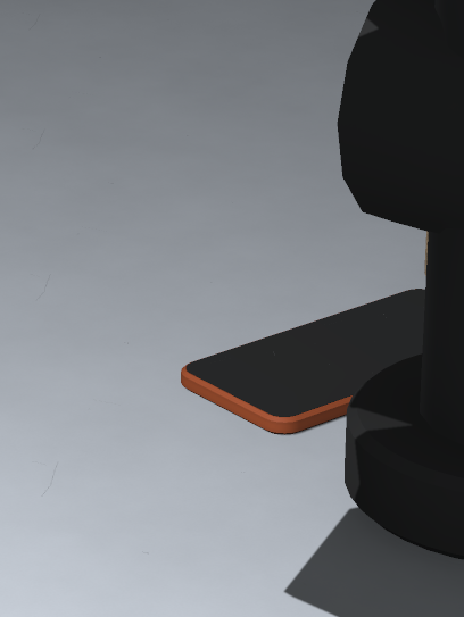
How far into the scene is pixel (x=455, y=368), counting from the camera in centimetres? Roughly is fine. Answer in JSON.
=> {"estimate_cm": 116}
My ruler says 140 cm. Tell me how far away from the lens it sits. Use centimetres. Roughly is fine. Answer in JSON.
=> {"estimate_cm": 140}
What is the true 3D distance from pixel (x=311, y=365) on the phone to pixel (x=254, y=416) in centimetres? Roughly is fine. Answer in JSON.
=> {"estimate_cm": 6}
